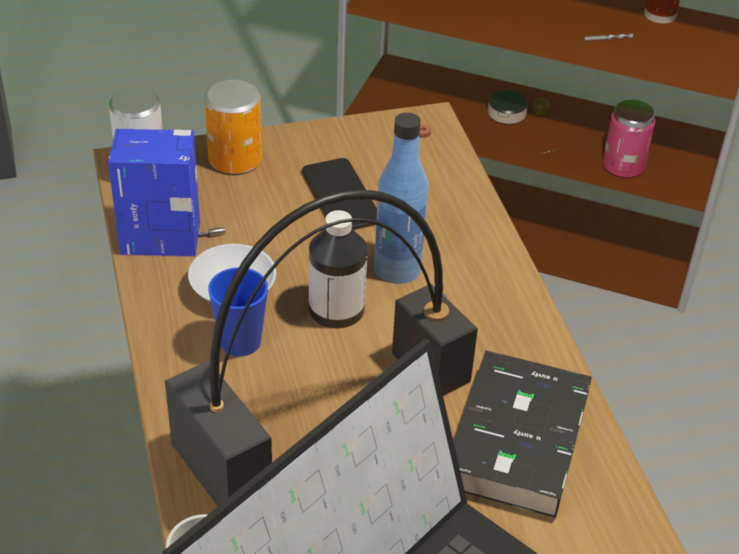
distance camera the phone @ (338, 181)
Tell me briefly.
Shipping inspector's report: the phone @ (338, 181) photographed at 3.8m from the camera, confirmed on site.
From what you told me, 3.8m.

